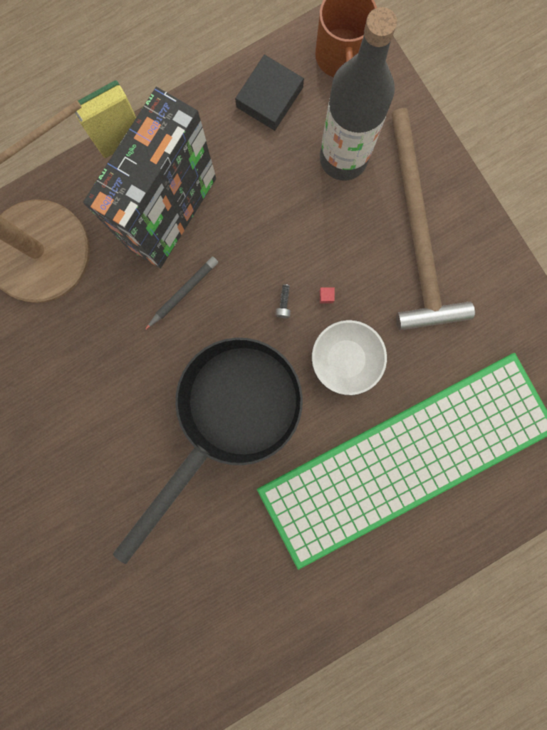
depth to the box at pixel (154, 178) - 637 mm
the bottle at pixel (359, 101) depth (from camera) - 636 mm
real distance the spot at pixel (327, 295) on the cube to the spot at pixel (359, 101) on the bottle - 268 mm
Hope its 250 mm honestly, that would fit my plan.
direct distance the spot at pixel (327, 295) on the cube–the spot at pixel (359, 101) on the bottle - 268 mm
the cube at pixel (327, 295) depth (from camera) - 808 mm
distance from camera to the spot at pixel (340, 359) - 818 mm
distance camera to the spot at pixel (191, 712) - 788 mm
